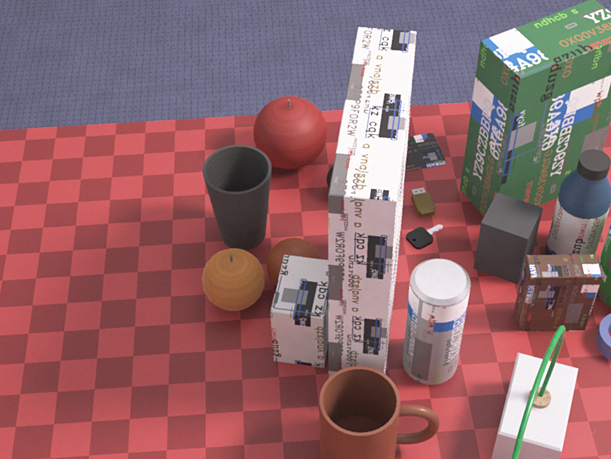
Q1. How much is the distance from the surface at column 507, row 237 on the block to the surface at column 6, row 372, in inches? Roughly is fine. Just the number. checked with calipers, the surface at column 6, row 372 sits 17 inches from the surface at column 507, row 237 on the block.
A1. 17

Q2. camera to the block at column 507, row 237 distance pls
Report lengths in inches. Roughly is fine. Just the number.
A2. 34

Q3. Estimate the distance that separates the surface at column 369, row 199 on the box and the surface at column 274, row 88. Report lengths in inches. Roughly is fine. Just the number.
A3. 58

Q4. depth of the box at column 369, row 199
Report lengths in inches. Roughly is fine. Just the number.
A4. 25

